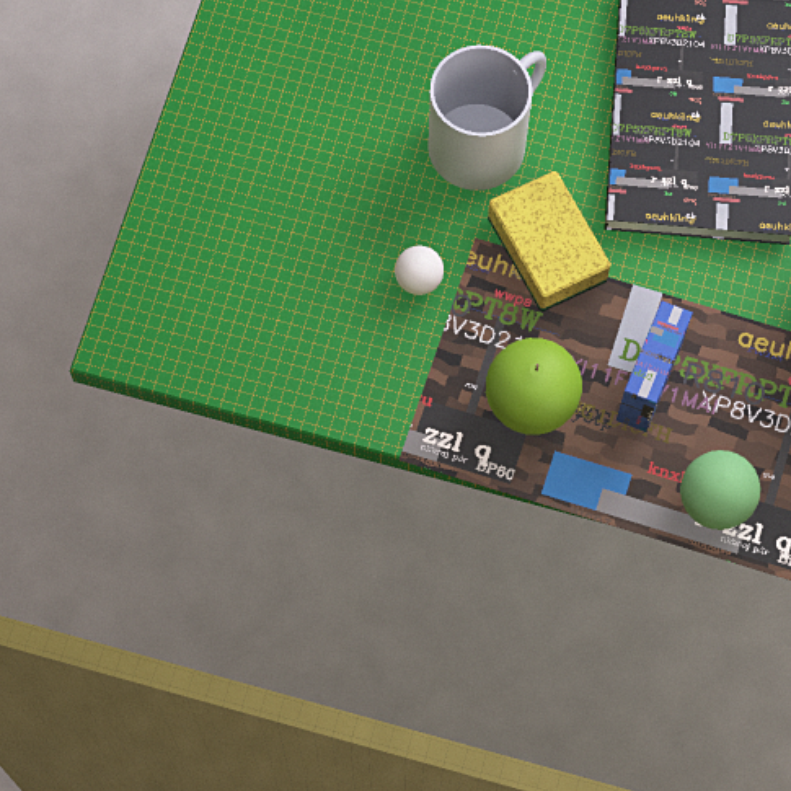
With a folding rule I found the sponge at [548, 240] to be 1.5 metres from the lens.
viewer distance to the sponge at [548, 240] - 1.5 metres
